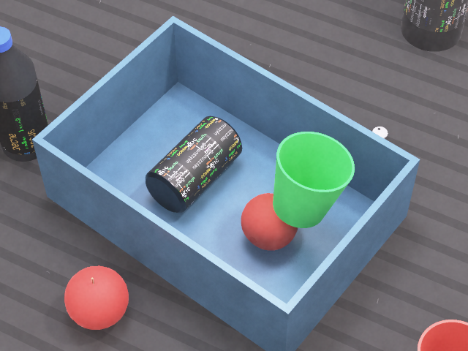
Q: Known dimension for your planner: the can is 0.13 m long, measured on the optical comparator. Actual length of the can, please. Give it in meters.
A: 0.13 m
